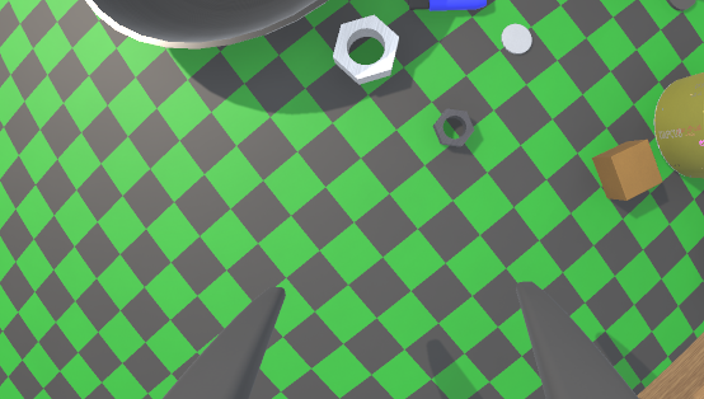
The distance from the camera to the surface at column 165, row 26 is 0.25m.
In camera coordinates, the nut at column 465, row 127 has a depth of 0.27m.
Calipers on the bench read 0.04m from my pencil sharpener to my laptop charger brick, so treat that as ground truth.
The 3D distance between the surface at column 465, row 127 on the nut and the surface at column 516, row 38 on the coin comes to 0.06m.
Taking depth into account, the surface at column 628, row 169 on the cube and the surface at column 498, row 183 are 0.07m apart.
